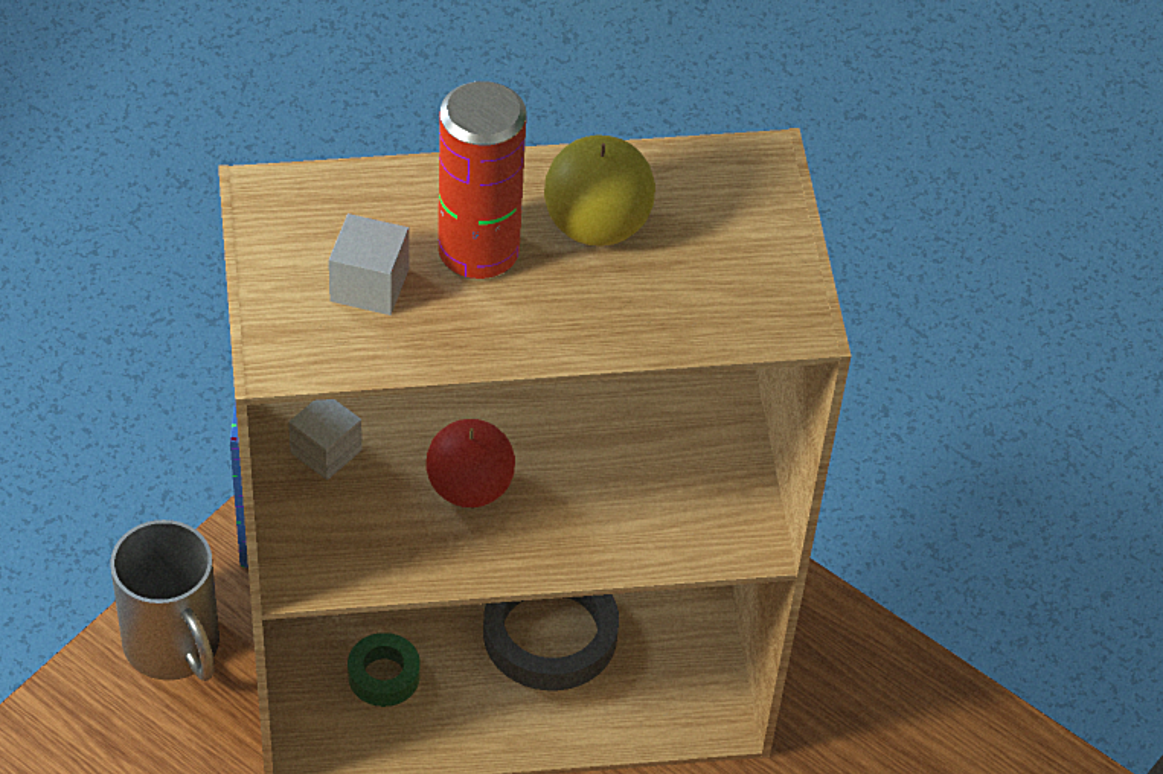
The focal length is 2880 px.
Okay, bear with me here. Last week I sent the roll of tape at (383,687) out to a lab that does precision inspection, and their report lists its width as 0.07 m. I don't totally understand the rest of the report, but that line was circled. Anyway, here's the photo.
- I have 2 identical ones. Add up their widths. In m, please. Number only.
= 0.14
